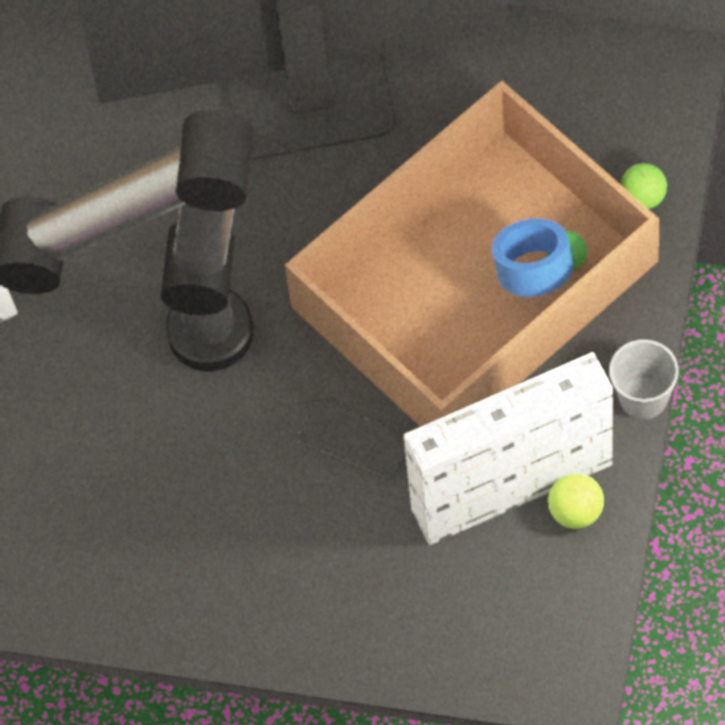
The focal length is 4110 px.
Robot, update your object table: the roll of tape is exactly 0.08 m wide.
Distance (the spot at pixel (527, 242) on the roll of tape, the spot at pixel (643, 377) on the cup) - 0.19 m
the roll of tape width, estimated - 0.08 m
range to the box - 4.13 m
